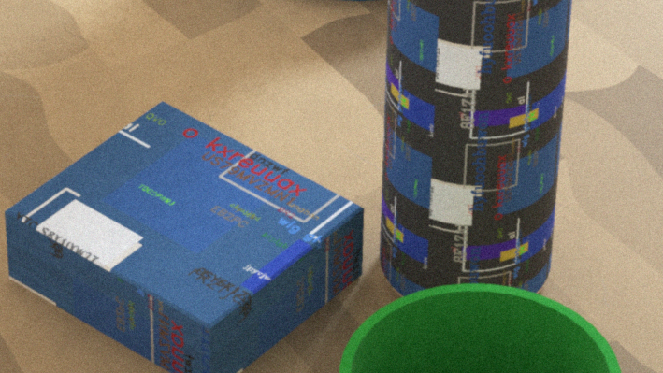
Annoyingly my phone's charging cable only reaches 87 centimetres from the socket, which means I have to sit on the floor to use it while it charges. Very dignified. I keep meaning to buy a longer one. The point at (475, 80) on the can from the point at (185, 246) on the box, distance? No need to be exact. 11 centimetres
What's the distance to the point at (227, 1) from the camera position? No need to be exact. 104 centimetres
